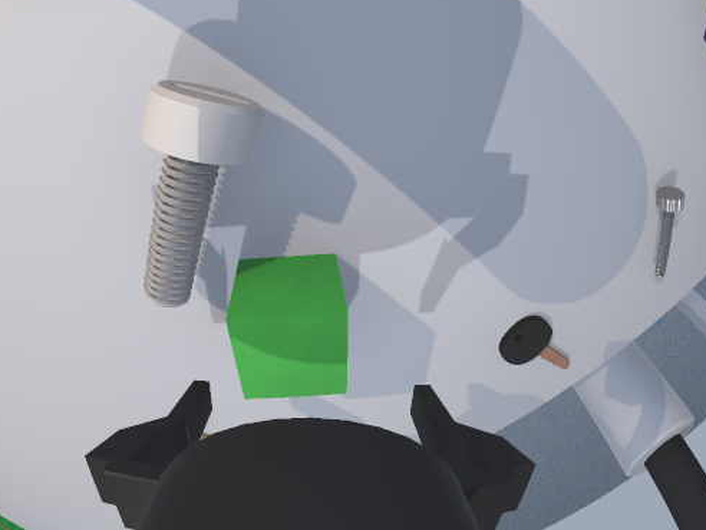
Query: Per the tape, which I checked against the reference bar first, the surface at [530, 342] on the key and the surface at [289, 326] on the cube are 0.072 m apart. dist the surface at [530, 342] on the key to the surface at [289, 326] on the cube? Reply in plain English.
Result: A string stretched from the surface at [530, 342] on the key to the surface at [289, 326] on the cube would measure 0.072 m.
